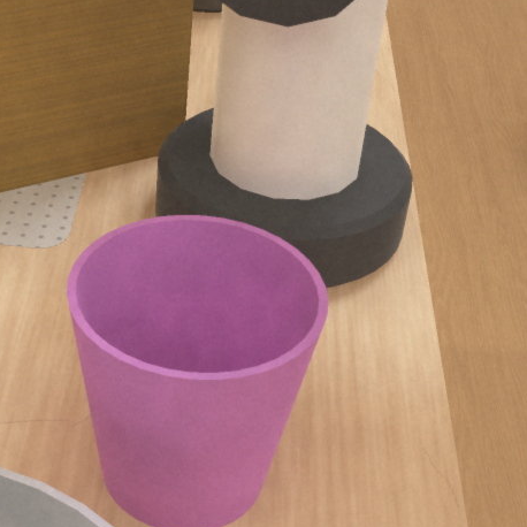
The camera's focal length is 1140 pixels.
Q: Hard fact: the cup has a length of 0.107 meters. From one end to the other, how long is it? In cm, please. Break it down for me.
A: True size = 10.7 cm (from the question)
No estimate is needed, so the answer is 10.7 cm.
